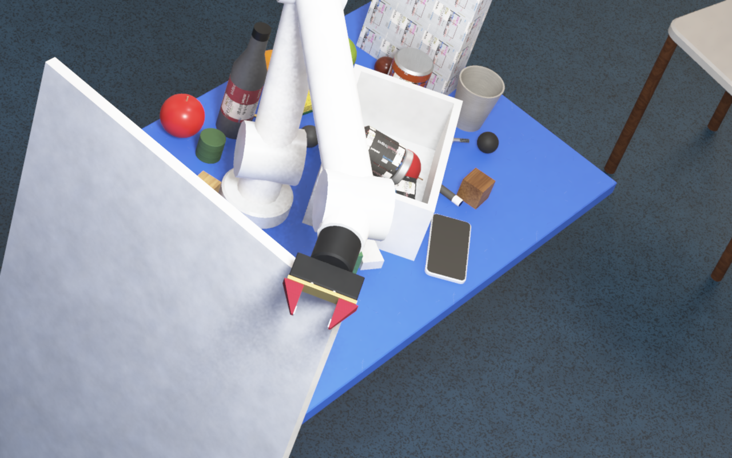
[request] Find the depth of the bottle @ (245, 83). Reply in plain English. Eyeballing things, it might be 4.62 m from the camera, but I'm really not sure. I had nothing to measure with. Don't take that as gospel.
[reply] Along the camera's viewing axis, the bottle @ (245, 83) is 3.5 m out.
